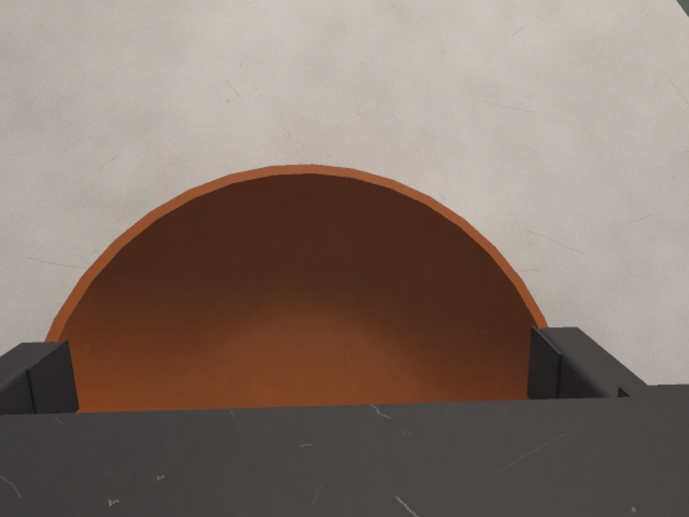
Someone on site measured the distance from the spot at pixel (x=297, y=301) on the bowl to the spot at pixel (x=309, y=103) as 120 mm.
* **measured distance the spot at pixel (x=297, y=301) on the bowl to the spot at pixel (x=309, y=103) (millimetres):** 120
